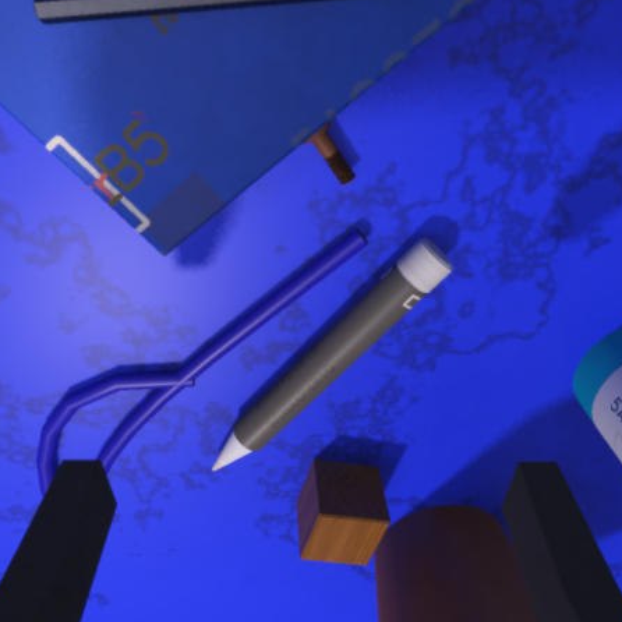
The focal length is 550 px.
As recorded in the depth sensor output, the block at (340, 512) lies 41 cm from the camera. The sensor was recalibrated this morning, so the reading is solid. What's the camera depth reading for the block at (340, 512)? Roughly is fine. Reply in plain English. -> 41 cm from the camera.
